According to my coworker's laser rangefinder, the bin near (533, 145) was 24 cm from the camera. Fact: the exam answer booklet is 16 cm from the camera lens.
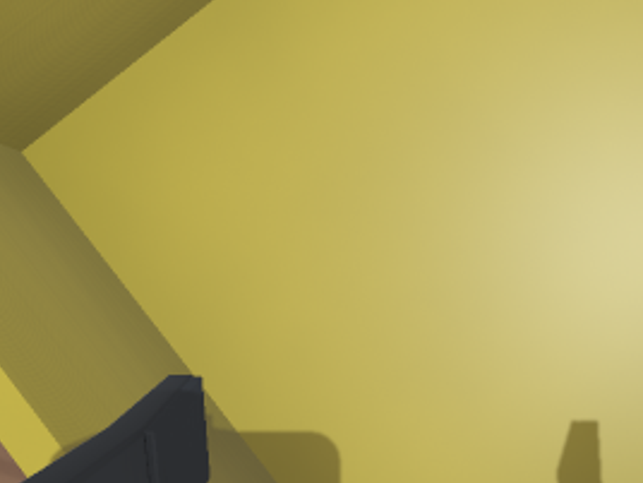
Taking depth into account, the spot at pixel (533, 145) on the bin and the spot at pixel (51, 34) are 12 cm apart.
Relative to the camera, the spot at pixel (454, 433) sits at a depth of 24 cm.
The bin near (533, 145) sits 24 cm from the camera.
